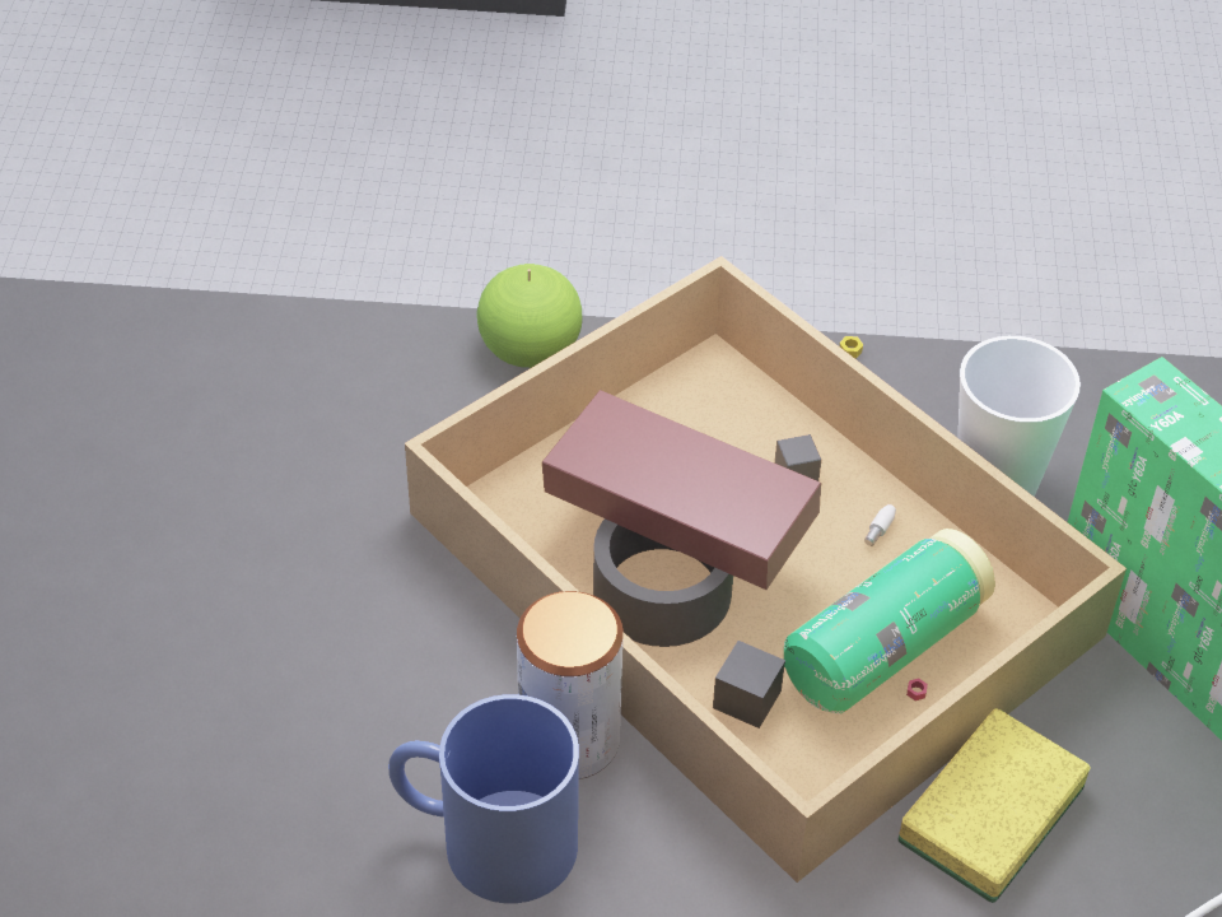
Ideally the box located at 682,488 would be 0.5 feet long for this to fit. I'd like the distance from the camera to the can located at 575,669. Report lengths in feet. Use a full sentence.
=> The scene depth at the can located at 575,669 is 4.3 feet.
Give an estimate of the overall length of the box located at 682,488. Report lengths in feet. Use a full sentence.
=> The overall length of the box located at 682,488 works out to 0.6 feet.
